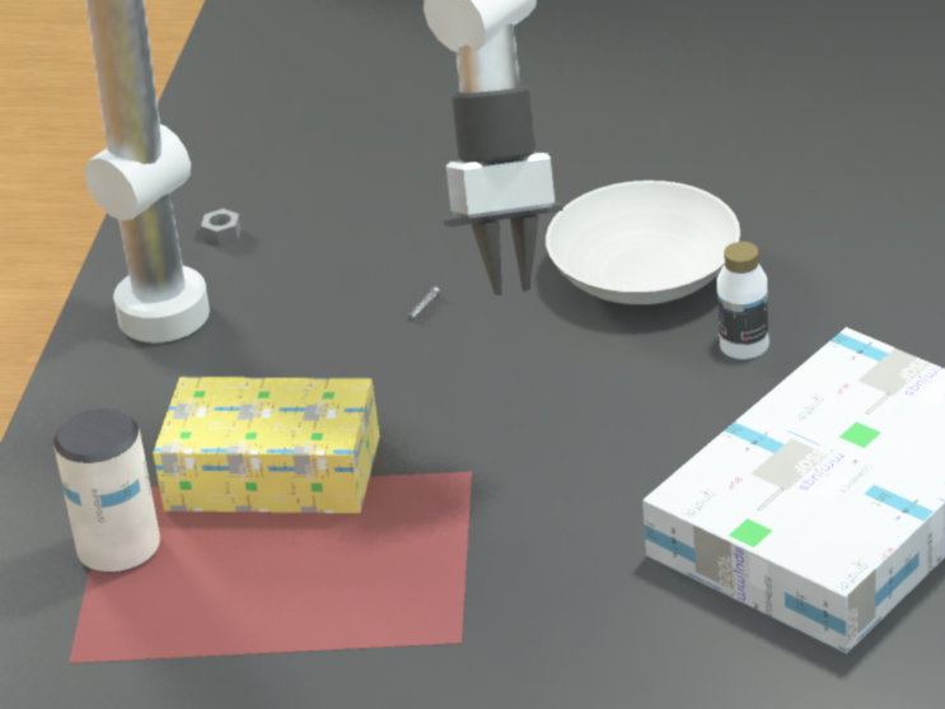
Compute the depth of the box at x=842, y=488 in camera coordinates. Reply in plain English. It's about 7.4 feet away.
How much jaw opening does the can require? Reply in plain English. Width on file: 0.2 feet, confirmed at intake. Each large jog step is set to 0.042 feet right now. The stated value is 0.2 feet.
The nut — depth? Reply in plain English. The camera is 8.3 feet from the nut.
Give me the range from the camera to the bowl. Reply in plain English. 8.2 feet.
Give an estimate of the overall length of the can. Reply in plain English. 0.4 feet.
